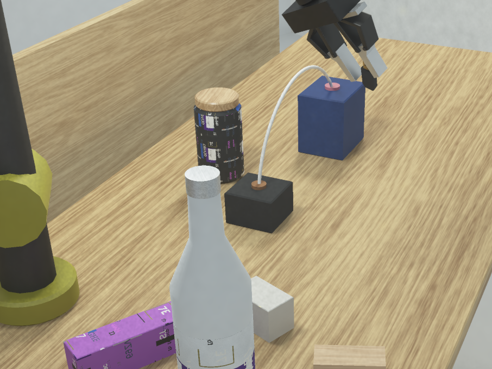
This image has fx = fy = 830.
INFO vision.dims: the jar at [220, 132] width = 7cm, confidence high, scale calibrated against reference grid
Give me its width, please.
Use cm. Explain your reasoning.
Real span = 7.0 cm (given)
So the width is 7.0 cm.
